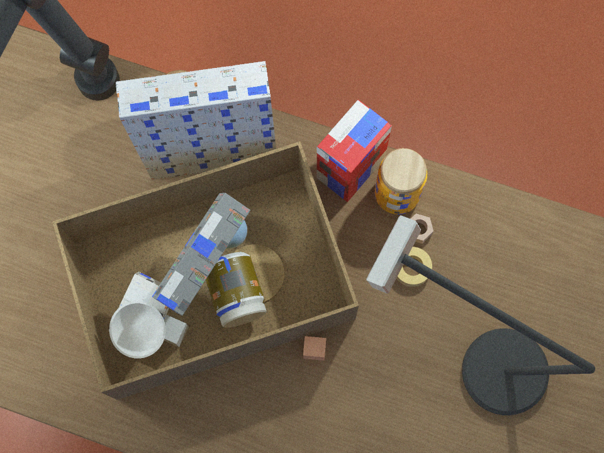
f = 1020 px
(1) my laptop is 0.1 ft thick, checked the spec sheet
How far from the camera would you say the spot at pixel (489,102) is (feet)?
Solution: 7.9
